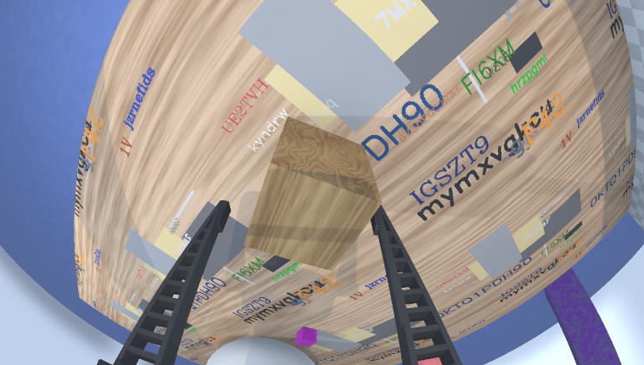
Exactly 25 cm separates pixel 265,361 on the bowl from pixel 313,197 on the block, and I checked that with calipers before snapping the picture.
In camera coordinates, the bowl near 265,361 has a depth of 24 cm.
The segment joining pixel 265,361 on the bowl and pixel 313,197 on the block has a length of 25 cm.
